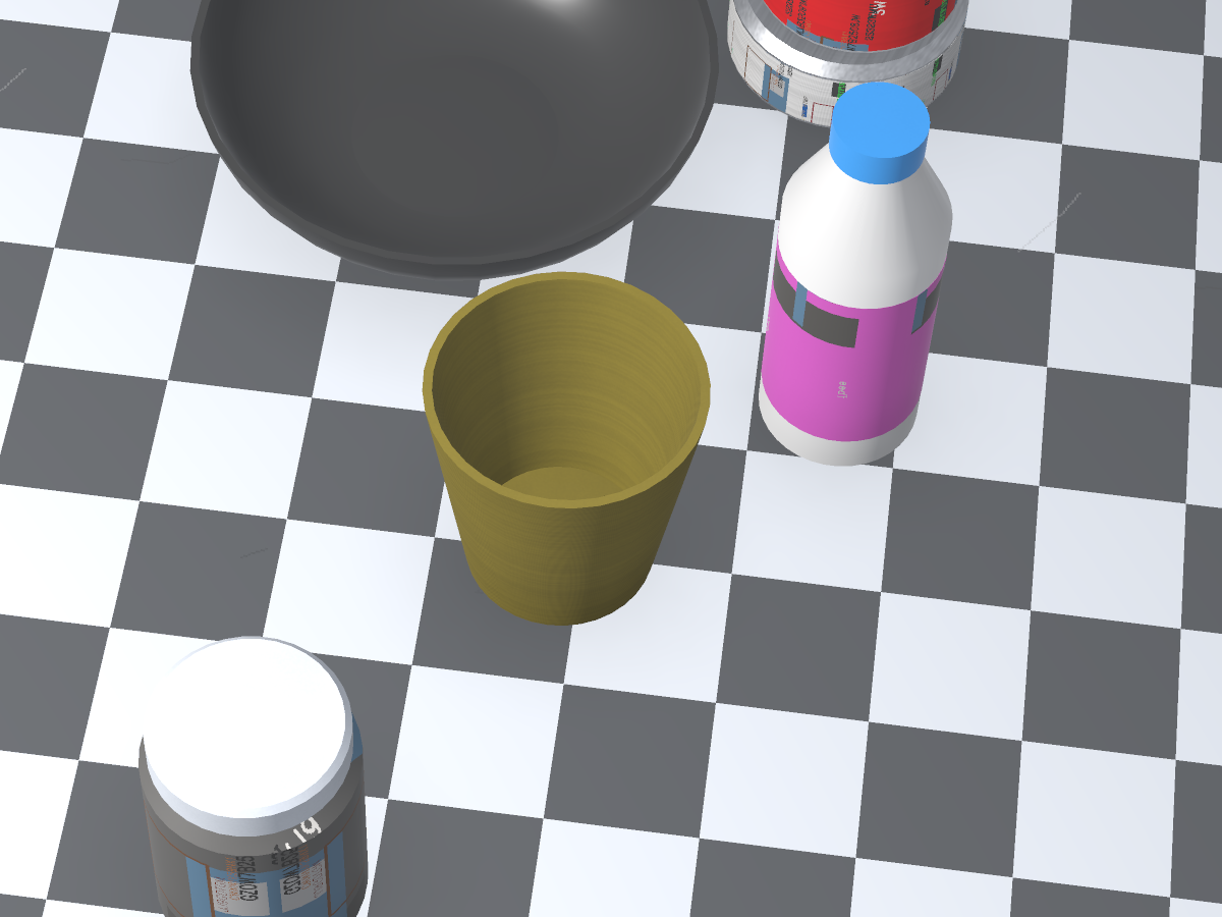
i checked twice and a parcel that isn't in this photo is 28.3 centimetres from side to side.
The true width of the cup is 8.5 centimetres.
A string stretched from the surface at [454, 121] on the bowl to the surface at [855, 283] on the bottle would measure 21.5 centimetres.
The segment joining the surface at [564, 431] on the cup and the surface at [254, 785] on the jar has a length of 21.4 centimetres.
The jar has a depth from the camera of 102.6 centimetres.
